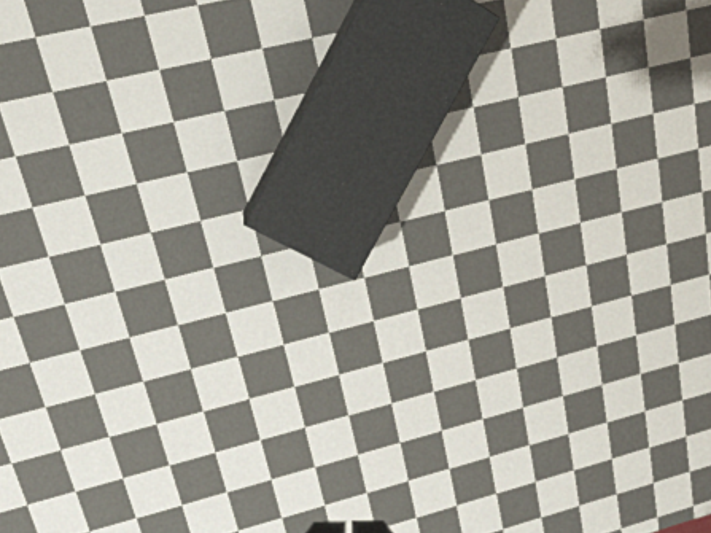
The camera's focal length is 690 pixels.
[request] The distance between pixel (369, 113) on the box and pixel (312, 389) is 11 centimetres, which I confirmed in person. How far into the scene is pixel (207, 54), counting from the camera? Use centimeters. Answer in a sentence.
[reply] Pixel (207, 54) is at a depth of 23.3 centimetres.
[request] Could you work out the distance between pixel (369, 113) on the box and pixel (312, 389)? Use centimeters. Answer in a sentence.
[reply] Measured in 3D, the distance from pixel (369, 113) on the box to pixel (312, 389) is 11 centimetres.
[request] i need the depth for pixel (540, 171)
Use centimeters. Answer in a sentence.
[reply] Along the camera's viewing axis, pixel (540, 171) is 26.2 centimetres out.
